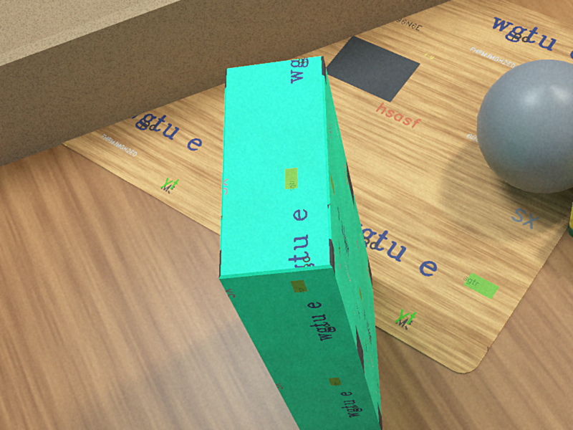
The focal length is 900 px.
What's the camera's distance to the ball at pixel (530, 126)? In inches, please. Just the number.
17
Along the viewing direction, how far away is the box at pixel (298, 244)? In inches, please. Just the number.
11
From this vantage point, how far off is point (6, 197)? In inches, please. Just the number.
21
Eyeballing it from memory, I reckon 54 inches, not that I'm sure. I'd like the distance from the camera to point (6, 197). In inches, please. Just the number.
21
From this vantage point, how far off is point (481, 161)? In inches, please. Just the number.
19
